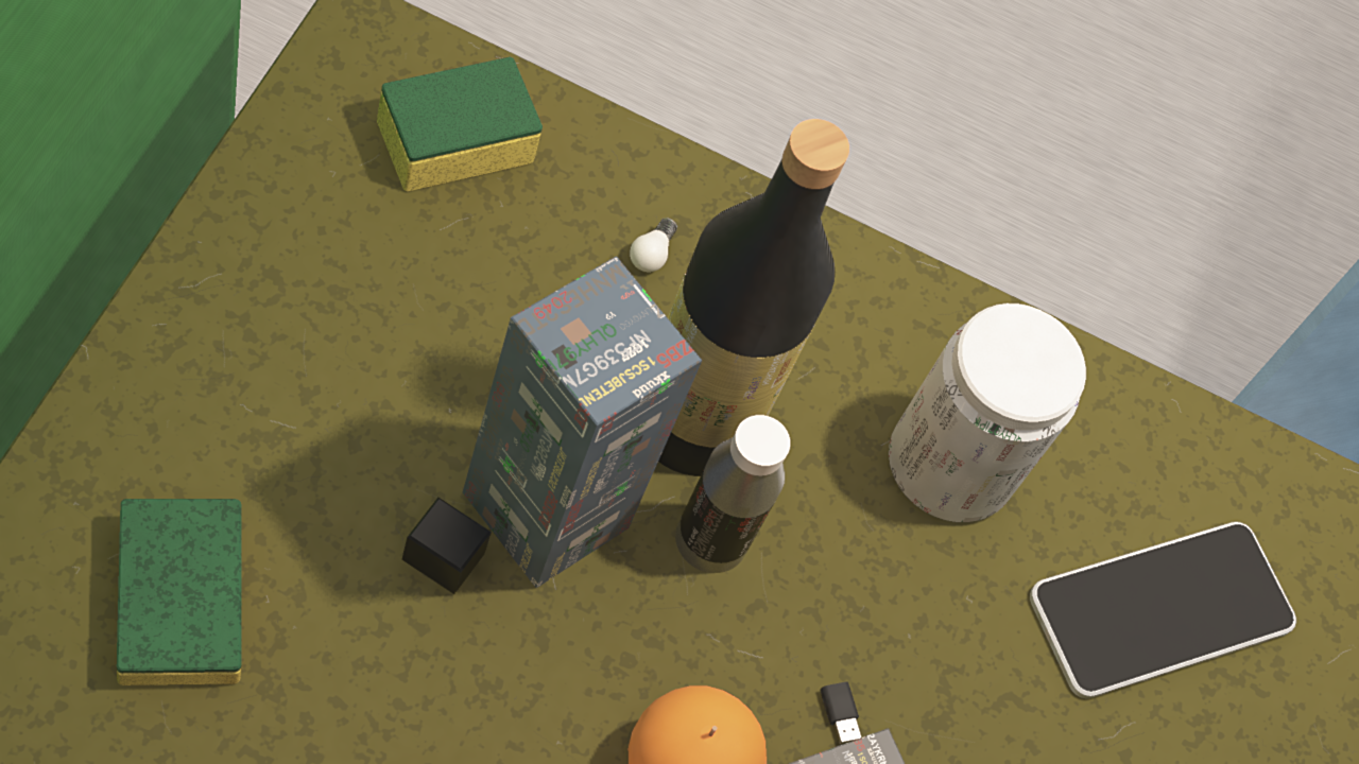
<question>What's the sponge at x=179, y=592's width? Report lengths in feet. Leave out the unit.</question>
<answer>0.2</answer>
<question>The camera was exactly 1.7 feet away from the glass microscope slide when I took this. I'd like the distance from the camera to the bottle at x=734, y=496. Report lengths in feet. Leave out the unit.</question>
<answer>4.2</answer>
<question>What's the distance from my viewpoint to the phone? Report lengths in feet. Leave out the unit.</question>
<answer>4.6</answer>
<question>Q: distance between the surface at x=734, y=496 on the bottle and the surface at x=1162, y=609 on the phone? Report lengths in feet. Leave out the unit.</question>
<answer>1</answer>
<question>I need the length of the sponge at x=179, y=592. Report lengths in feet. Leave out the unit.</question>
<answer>0.3</answer>
